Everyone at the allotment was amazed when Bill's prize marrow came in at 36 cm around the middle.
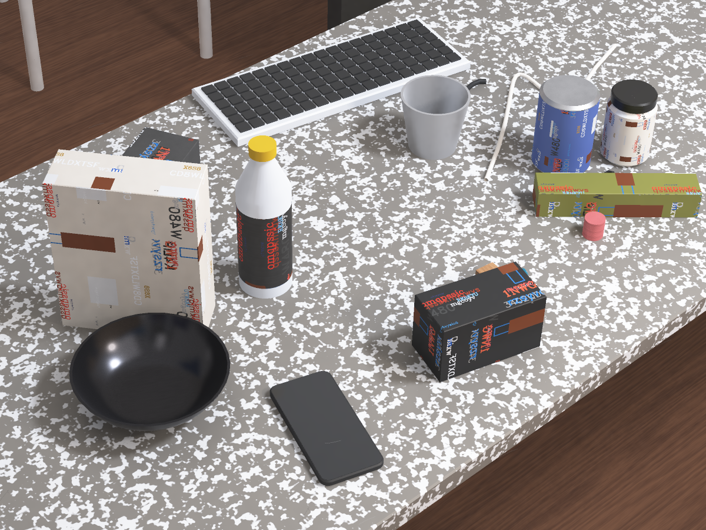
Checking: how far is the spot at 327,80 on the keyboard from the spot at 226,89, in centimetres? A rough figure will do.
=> 13 cm
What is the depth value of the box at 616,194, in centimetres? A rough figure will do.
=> 182 cm
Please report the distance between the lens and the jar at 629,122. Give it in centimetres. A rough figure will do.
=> 187 cm
